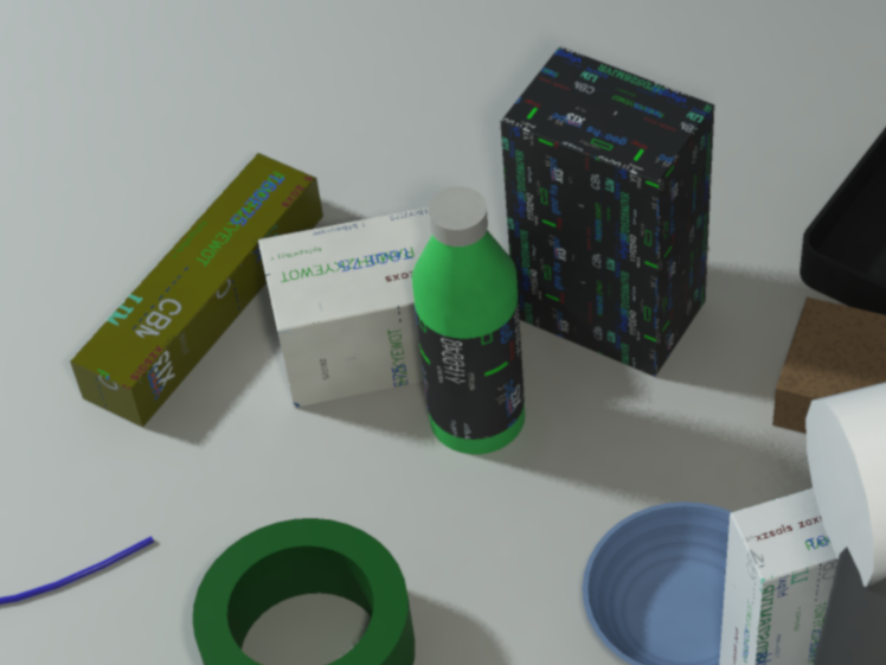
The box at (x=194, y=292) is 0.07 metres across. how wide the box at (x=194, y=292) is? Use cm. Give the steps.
Real span = 7.0 cm (from the question)
Answer: 7.0 cm
